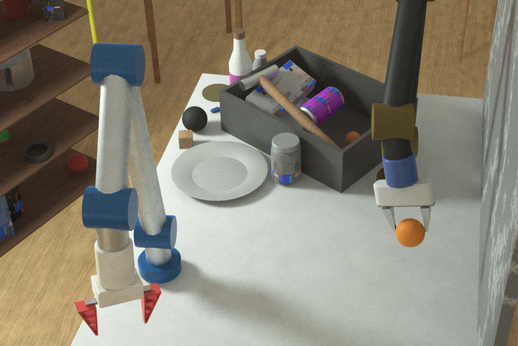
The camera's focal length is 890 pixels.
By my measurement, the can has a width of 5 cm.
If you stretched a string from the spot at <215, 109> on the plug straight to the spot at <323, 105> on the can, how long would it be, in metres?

I get 0.26 m.

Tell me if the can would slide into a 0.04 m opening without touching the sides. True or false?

false

